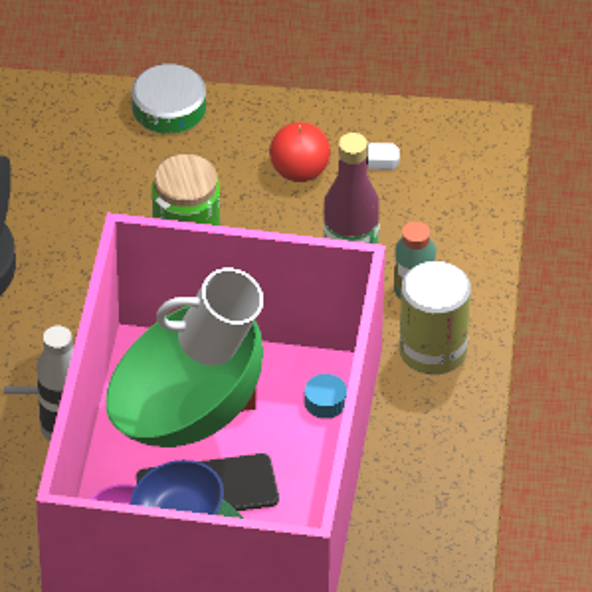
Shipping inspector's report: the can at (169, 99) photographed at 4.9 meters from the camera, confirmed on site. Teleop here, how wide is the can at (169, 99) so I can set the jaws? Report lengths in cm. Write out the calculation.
Distance = 490.0 cm (from the question)
Edge pixels: (133, 98), (204, 98)
Size in the image = 204 - 133 = 71 px
Focal length: about 4330 px
Actual size = distance * size in the image / focal length = 490.0 * 71 / 4330 = 8.0 cm
